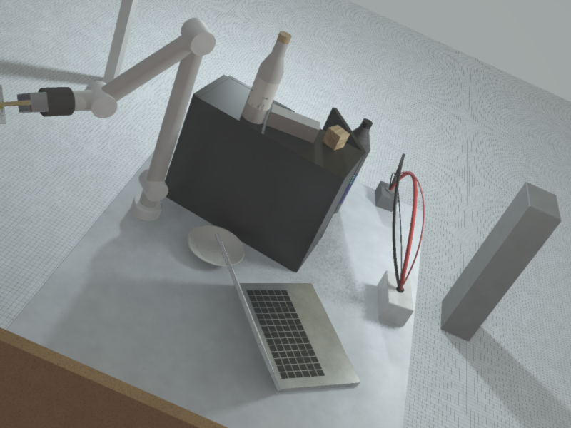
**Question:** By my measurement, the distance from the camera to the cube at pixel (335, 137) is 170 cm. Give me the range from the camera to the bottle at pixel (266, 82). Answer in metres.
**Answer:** 1.61 metres

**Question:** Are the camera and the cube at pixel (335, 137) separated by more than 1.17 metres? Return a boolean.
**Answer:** true

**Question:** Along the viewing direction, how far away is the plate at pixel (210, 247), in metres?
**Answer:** 1.75 metres

